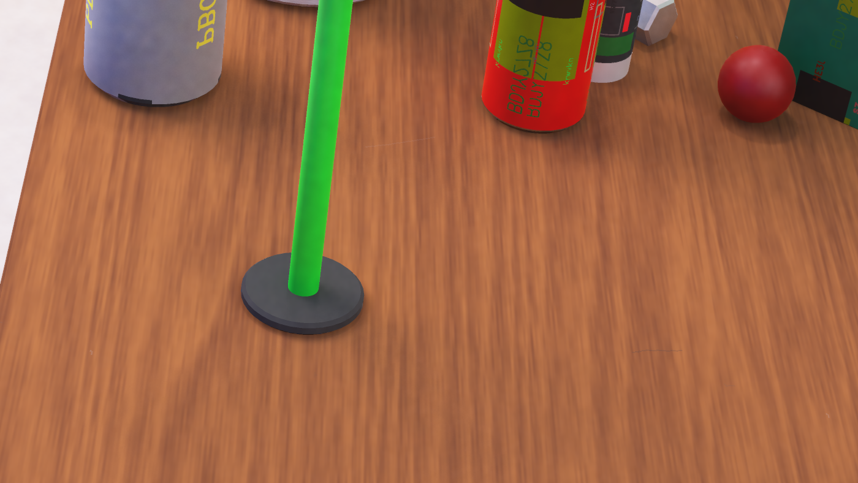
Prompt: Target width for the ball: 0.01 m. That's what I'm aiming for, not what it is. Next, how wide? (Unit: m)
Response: 0.05

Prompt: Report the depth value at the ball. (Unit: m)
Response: 1.42

